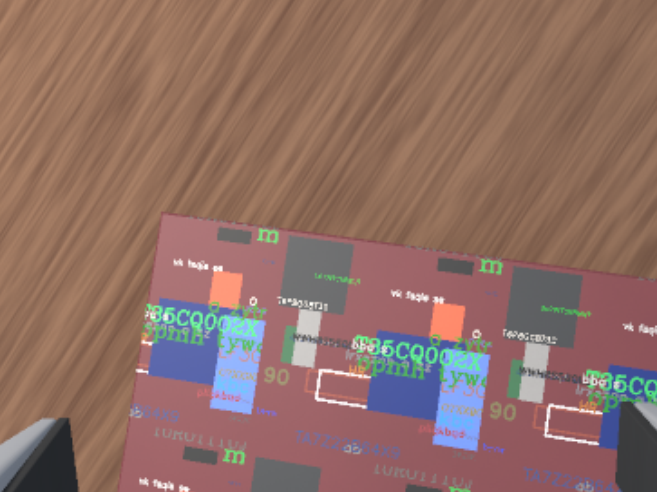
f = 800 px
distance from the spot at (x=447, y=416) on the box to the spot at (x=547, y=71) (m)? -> 0.126 meters
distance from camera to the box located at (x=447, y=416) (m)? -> 0.251 meters
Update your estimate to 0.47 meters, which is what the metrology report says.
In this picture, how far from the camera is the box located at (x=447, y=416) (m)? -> 0.47 meters
